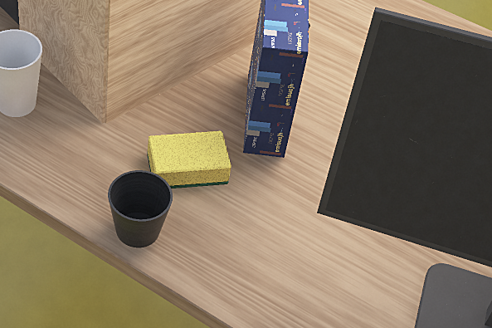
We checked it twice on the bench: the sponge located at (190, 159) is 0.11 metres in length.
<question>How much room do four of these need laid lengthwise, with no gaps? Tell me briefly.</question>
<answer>That comes to 0.44 metres.</answer>
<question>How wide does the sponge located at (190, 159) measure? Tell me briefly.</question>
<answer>0.08 metres</answer>
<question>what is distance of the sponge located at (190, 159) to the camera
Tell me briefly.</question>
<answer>The depth is 1.38 metres.</answer>
